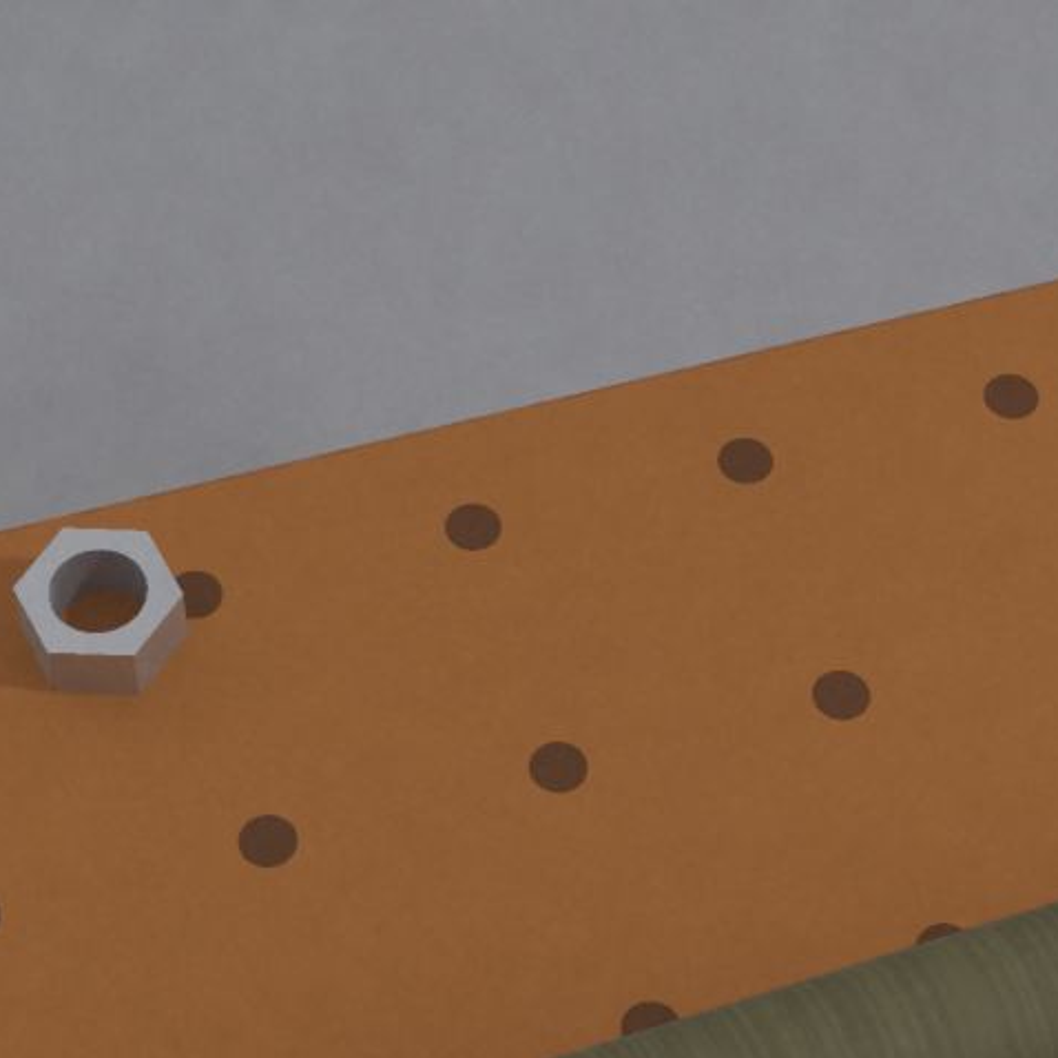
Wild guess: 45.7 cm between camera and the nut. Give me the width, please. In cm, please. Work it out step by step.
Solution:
Depth ≈ 44.5 cm
Endpoints: (18, 612), (184, 612)
Apparent size = 184 - 18 = 166 px
Focal length ≈ 3430 px
Actual size = depth · apparent size / focal length = 44.5 · 166 / 3430 = 2.2 cm
